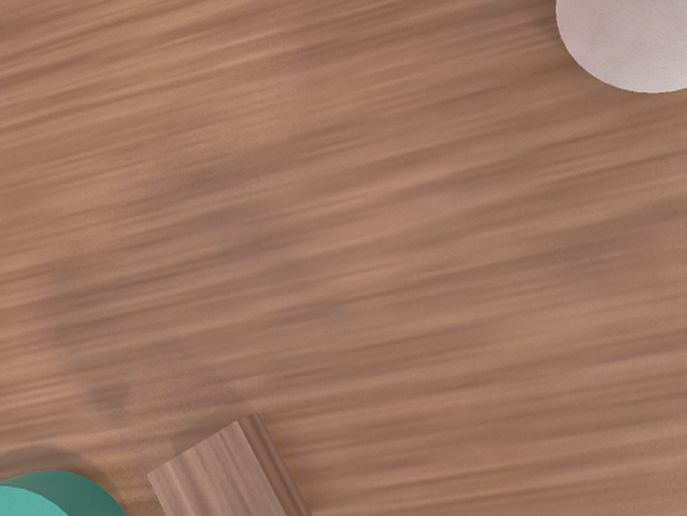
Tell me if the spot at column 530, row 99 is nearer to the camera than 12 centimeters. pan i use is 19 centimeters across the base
no
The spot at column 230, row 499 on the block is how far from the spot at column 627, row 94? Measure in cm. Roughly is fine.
approx. 14 centimeters
